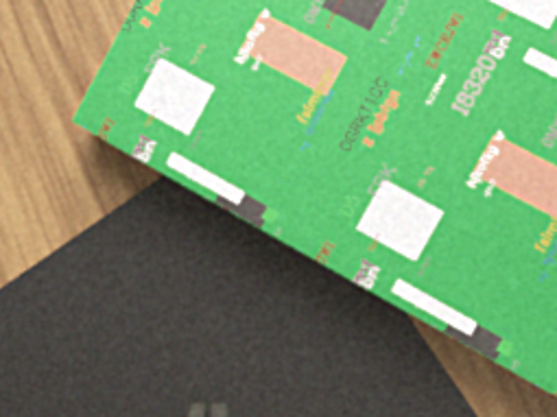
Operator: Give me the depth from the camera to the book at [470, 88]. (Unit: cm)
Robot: 19.1
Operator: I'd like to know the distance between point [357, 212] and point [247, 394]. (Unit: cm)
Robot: 9
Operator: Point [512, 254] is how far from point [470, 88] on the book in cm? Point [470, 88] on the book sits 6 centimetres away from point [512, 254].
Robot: 6
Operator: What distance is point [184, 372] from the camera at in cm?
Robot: 22.5
